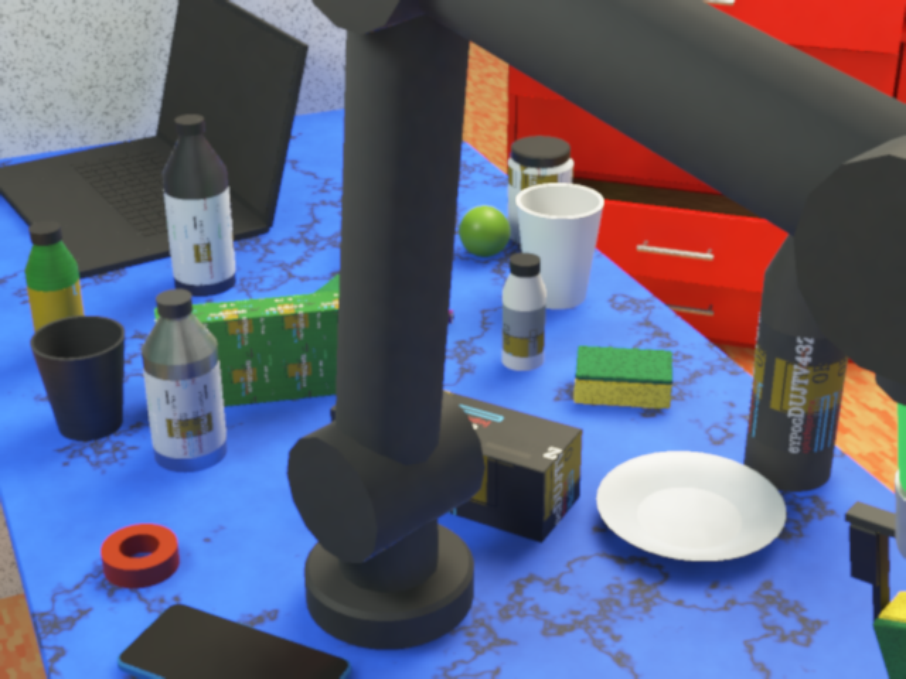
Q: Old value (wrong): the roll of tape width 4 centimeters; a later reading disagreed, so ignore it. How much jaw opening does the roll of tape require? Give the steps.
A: Depth ≈ 112.6 cm
Endpoints: (101, 555), (179, 555)
Span in pixels = 179 − 101 = 78 px
Focal length ≈ 1430 px
Physical span = depth × span in pixels ÷ focal length = 112.6 × 78 ÷ 1430 = 6.1 cm
